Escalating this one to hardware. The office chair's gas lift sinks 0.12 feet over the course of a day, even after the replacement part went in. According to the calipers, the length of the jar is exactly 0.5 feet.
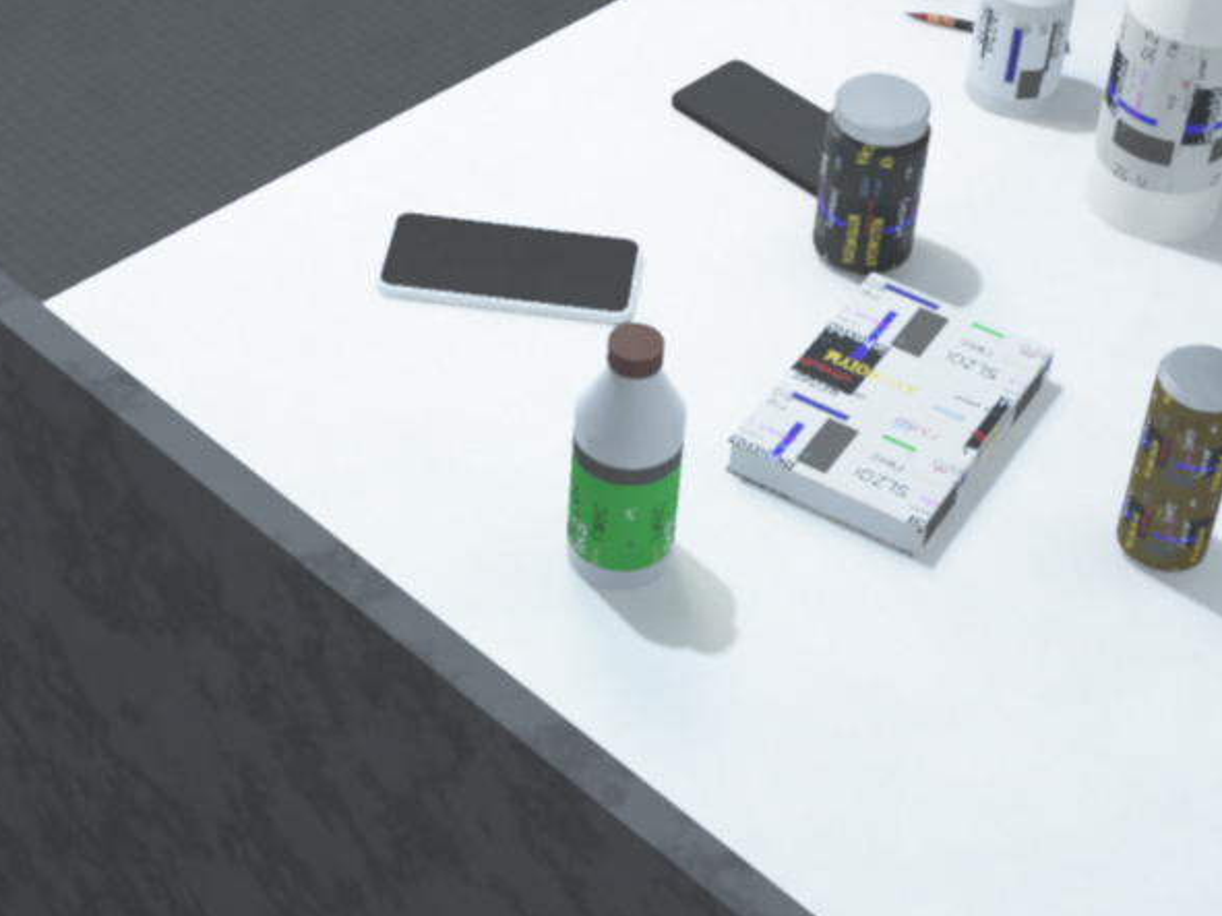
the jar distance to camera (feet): 6.4
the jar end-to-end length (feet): 0.5
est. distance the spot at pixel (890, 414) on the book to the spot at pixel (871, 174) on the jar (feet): 0.6
